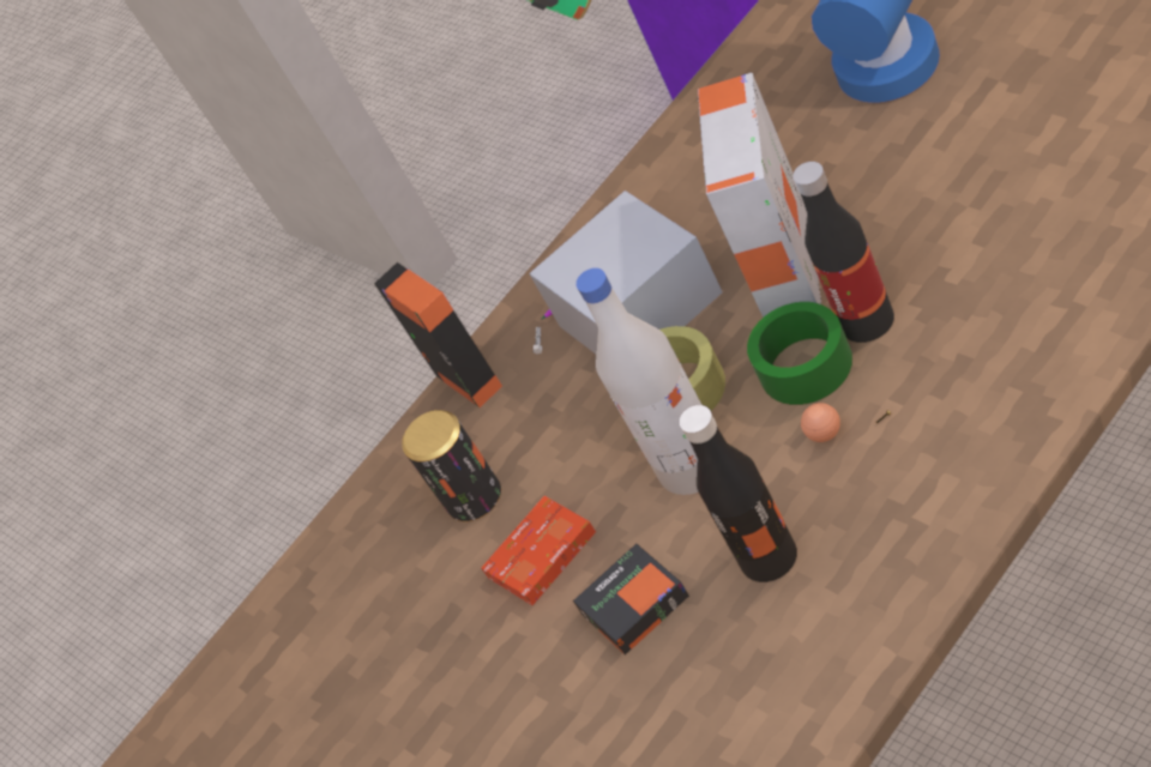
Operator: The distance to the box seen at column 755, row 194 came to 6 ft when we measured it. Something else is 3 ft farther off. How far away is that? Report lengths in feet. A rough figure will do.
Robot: 9
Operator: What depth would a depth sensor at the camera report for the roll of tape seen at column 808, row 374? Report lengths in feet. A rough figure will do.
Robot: 6
